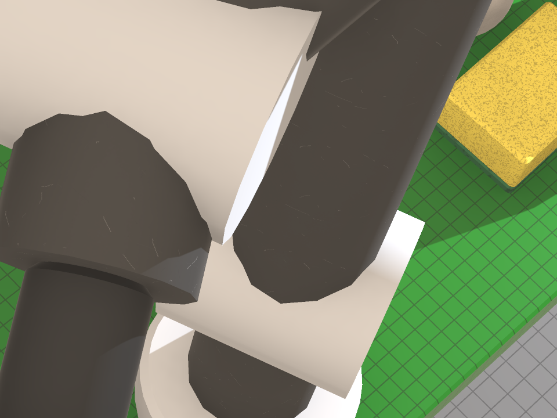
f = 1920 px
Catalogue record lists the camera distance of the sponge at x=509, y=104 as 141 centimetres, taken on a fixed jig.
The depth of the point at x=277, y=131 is 82 centimetres.
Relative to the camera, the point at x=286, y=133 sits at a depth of 97 centimetres.
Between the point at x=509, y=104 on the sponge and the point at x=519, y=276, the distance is 13 centimetres.
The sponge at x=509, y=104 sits 141 centimetres from the camera.
